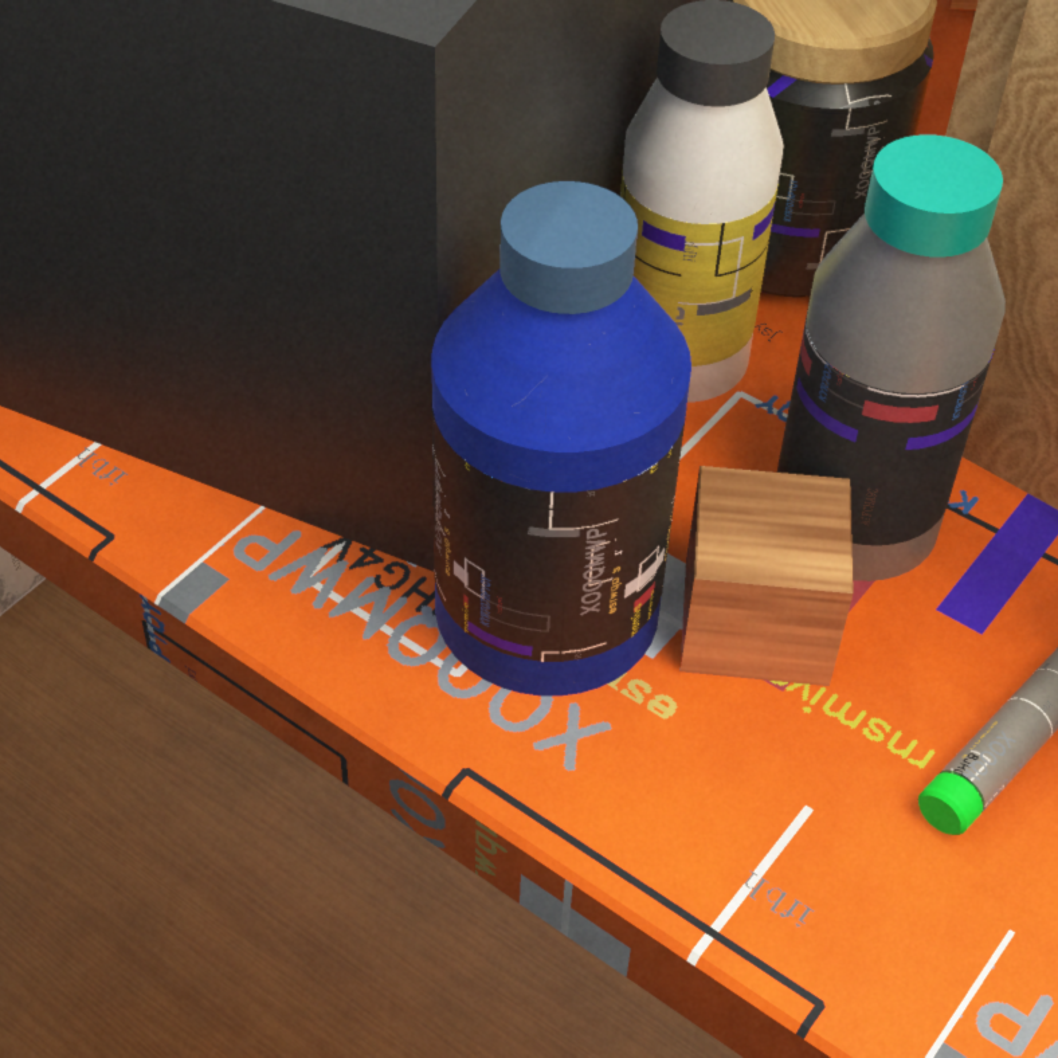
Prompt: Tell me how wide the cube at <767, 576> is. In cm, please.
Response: 4.1cm

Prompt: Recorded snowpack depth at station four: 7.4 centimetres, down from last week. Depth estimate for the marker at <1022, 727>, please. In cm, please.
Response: 45.4cm

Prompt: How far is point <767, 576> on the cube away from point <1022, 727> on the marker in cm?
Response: 7.4cm

